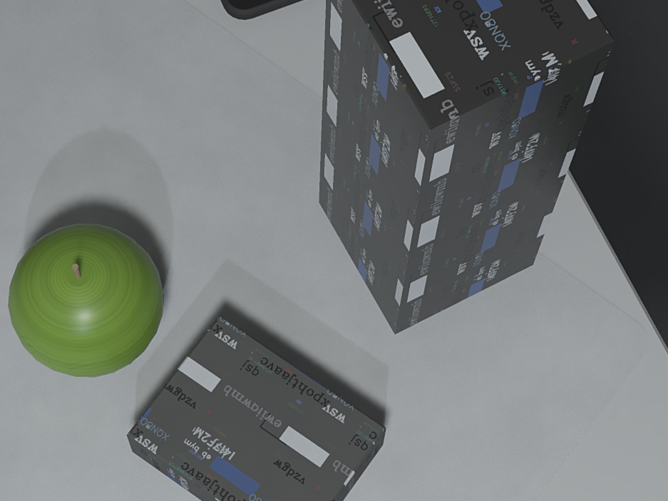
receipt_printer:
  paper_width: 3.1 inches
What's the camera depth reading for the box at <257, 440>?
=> about 27.7 inches
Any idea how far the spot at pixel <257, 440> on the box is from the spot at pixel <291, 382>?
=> about 1.1 inches
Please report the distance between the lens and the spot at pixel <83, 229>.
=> about 28 inches
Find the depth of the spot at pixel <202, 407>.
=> about 27.9 inches
